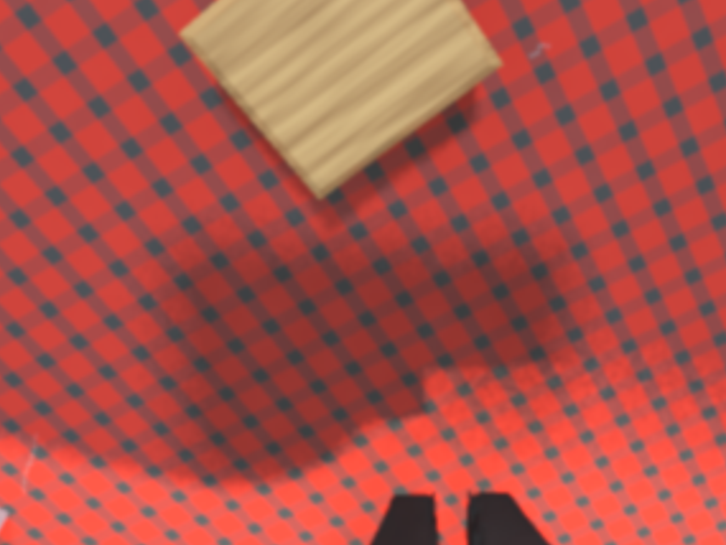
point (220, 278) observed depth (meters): 0.14
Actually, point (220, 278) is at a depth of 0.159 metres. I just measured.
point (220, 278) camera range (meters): 0.159
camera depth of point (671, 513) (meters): 0.19
